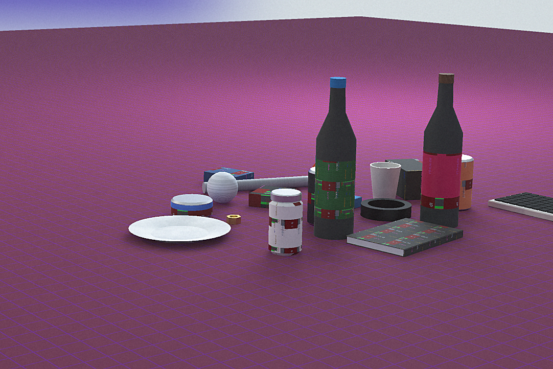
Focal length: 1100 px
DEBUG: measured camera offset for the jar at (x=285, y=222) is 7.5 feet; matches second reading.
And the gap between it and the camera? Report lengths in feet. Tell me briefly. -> From what you told me, 7.5 feet.
